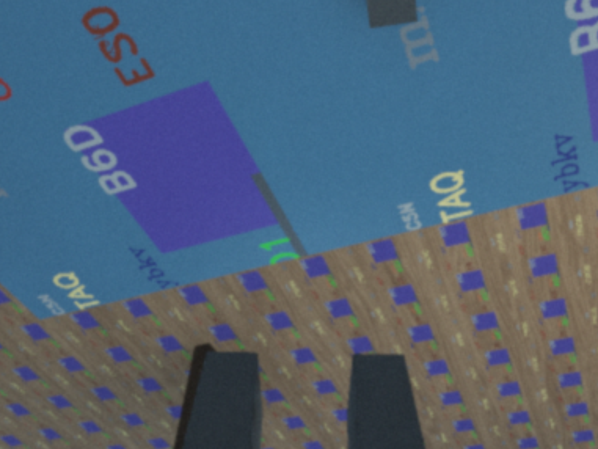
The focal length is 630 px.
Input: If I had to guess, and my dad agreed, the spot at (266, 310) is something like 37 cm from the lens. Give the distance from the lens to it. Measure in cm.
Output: approximately 154.7 cm
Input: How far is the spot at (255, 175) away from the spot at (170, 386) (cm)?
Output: approximately 148.8 cm
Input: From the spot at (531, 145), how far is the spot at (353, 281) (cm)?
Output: approximately 104.7 cm
